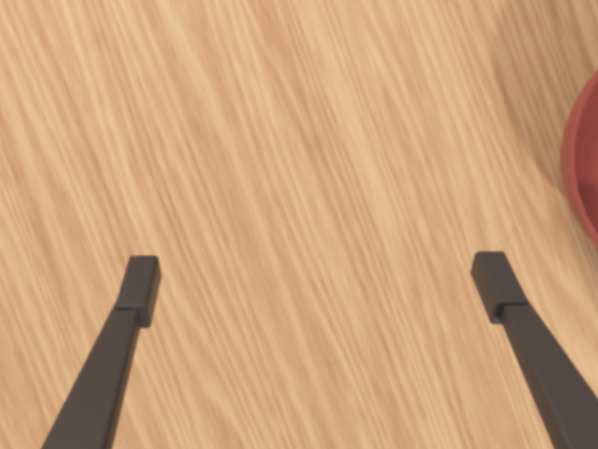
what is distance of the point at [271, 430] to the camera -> 38.7 cm.
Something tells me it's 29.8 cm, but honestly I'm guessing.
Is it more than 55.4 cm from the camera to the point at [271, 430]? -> No.
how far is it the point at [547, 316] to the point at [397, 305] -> 10 cm.
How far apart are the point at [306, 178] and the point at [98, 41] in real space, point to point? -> 16.5 cm.
